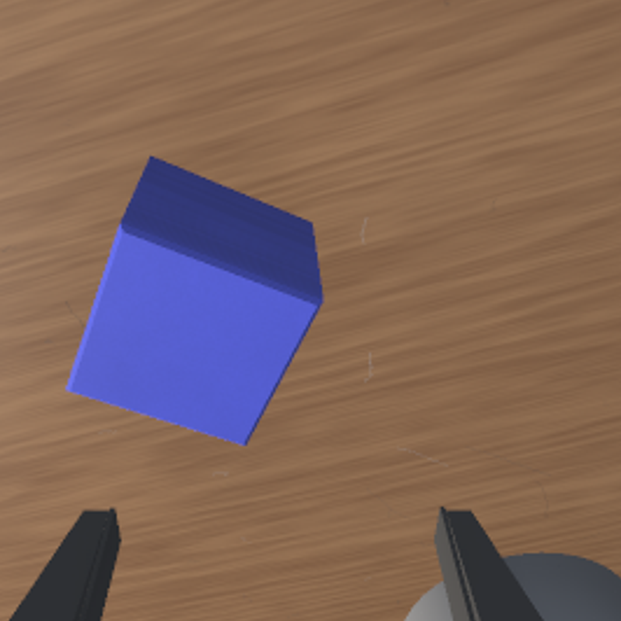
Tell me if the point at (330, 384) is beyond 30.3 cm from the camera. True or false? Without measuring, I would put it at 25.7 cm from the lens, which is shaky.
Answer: False
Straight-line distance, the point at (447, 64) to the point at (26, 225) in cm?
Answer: 11.7
